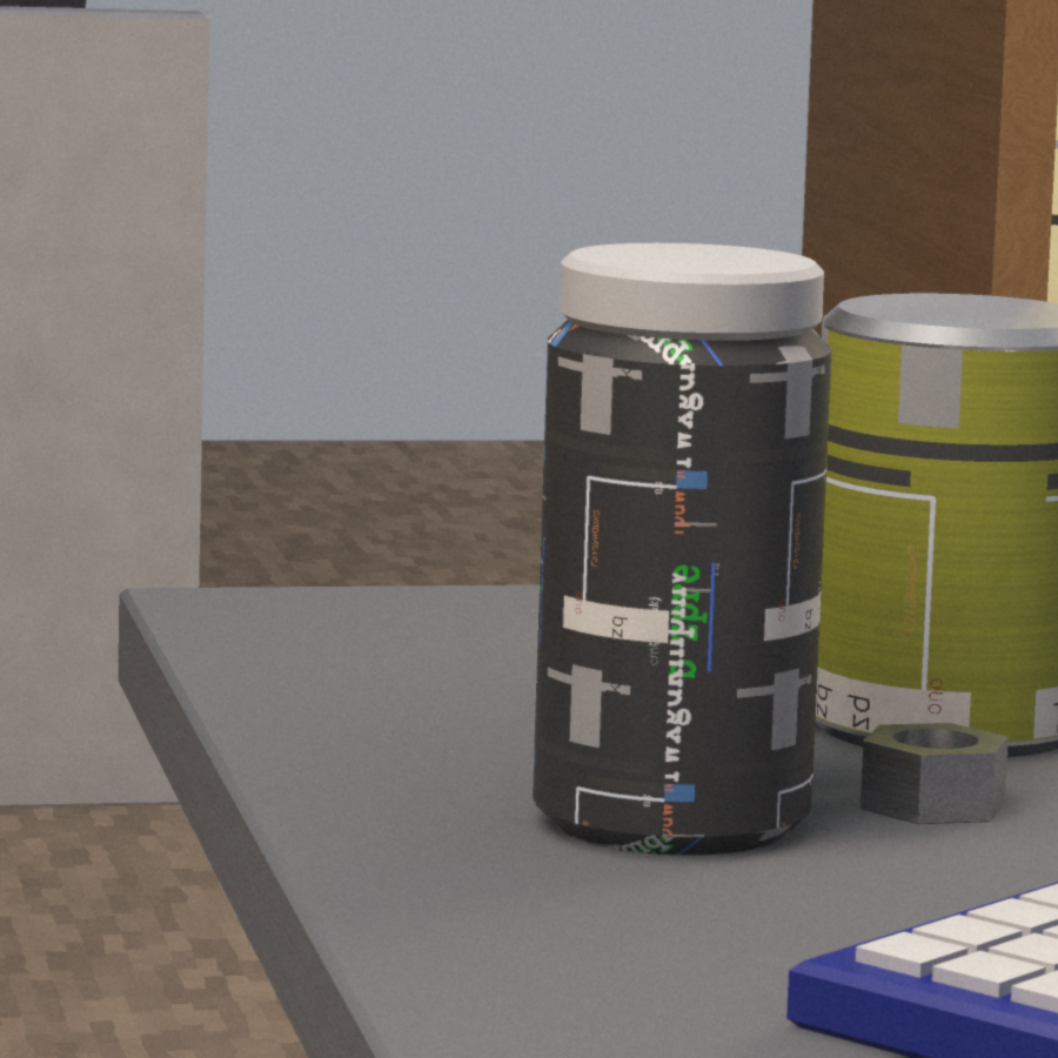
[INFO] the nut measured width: 3.4 cm
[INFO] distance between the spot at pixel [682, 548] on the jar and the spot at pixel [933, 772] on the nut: 9.7 cm
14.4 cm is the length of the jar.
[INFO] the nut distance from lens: 108.4 cm
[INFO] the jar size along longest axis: 14.4 cm
